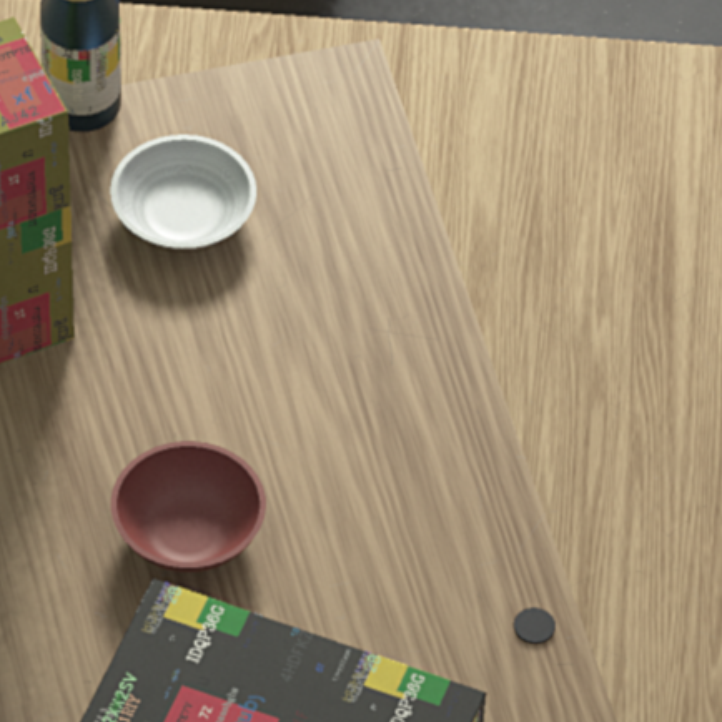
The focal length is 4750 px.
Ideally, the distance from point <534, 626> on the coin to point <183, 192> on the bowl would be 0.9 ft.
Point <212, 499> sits 7.9 ft from the camera.
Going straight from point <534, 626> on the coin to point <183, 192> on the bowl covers 1.1 ft.
